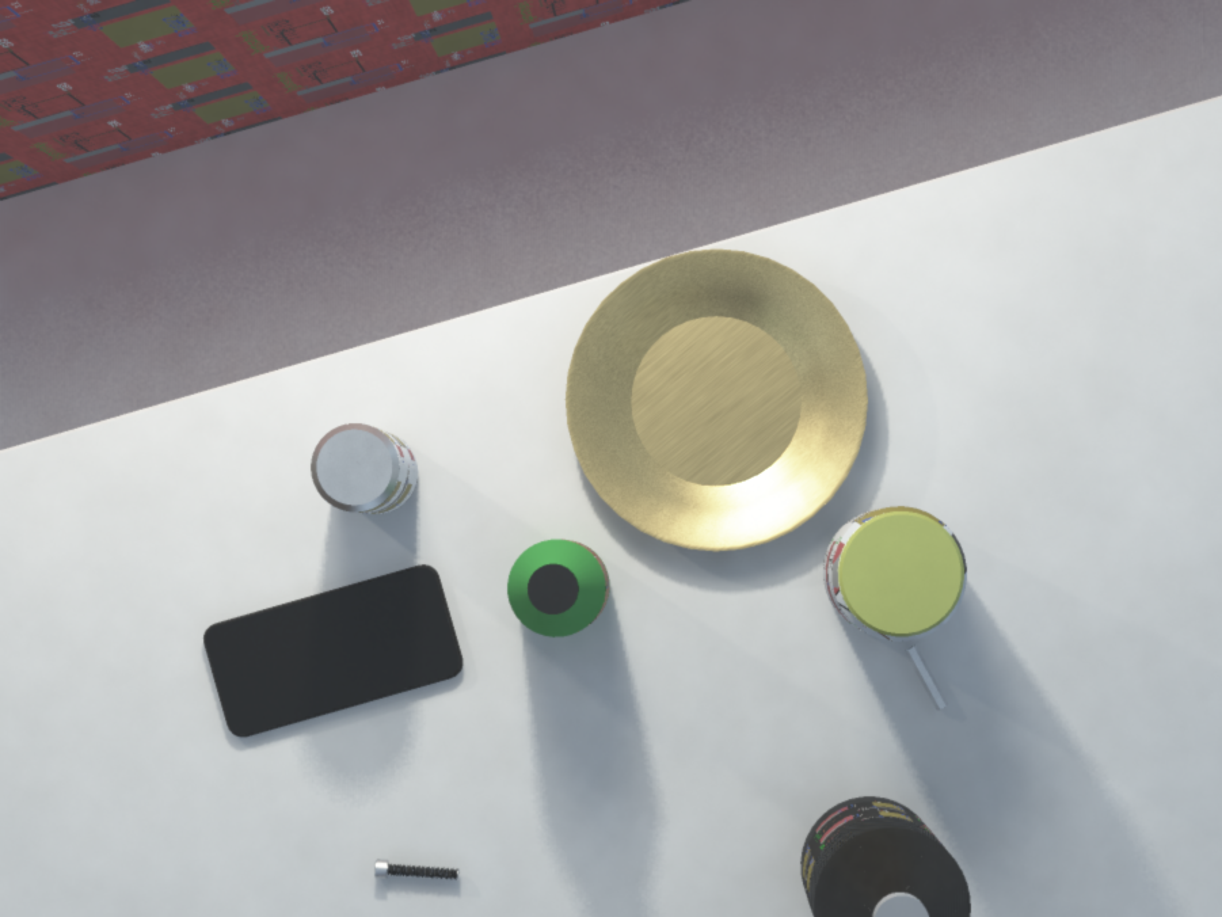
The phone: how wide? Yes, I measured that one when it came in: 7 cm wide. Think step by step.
Physical size = 7.0 cm (as stated)
There's nothing to calculate: the width is 7.0 cm.
